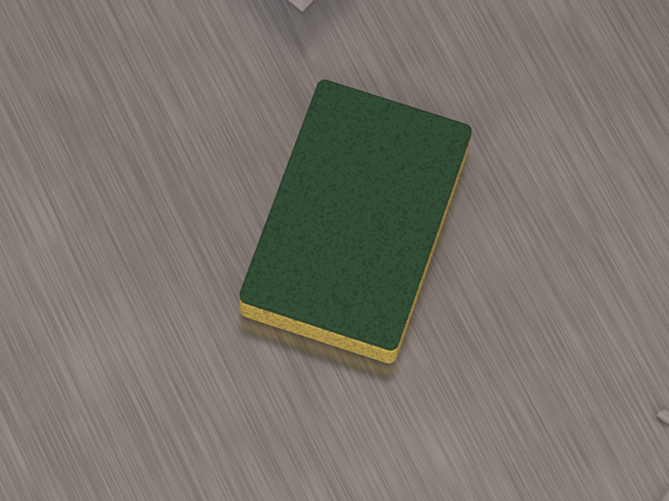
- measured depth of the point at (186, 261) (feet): 4.1
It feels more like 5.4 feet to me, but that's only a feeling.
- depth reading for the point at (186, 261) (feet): 4.1
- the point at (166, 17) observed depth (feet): 4.2
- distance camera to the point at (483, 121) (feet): 4.2
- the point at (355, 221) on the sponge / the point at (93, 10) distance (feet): 0.6
